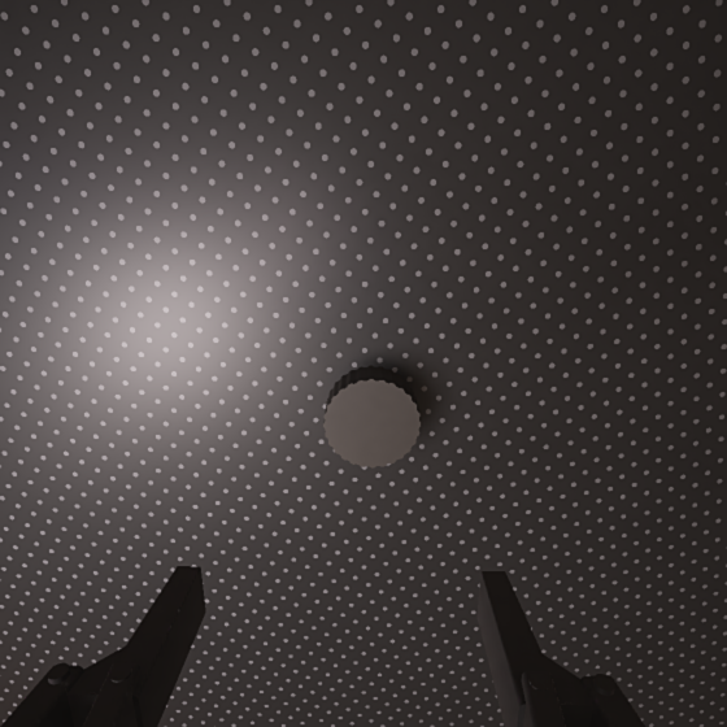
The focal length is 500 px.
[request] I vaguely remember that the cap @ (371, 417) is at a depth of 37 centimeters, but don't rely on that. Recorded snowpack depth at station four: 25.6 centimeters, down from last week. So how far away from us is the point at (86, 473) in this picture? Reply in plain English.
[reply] About 31.8 centimeters from the camera.
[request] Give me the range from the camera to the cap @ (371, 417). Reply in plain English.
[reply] 28 centimeters or so.
